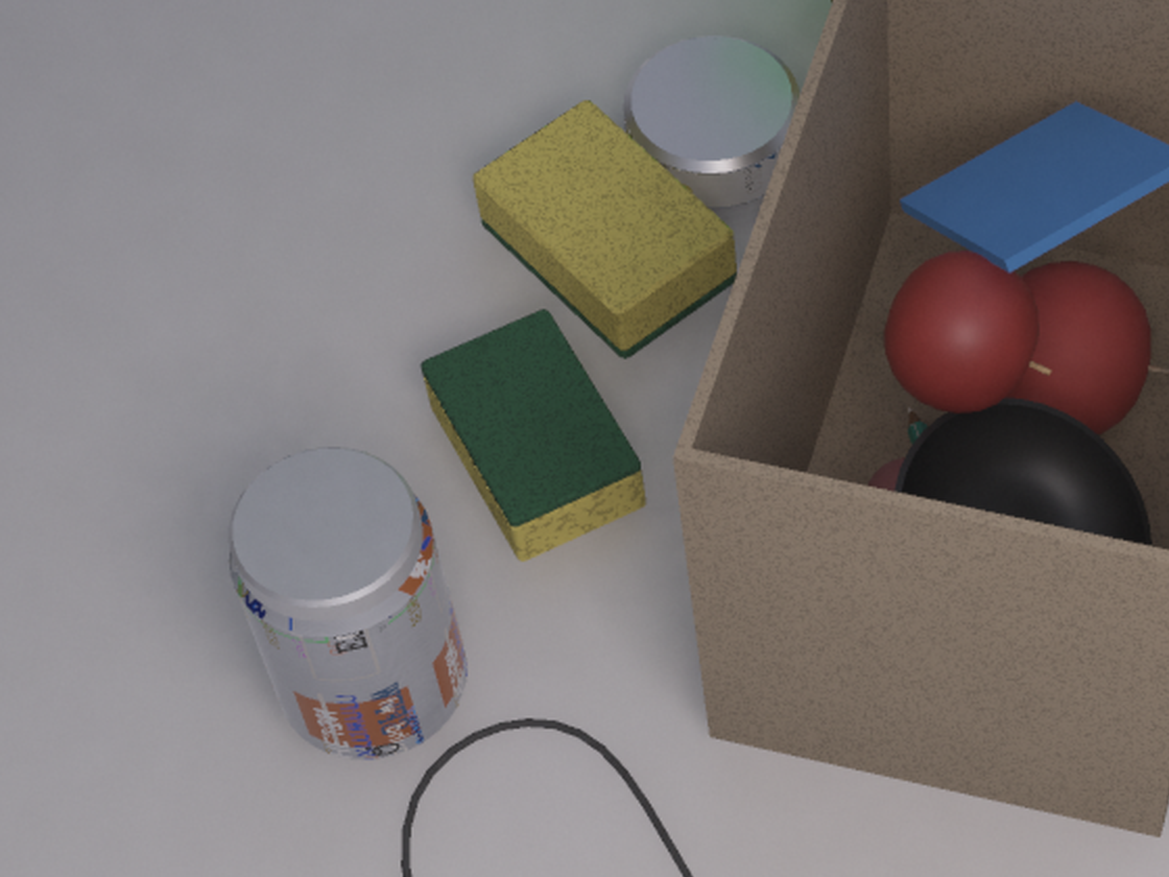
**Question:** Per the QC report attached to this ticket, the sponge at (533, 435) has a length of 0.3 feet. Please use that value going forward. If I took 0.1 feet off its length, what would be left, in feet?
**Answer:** Going by the figure you gave, it's 0.2 feet.

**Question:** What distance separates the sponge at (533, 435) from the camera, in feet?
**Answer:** 3.8 feet.

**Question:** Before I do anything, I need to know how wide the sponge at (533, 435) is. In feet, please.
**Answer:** 0.2 feet

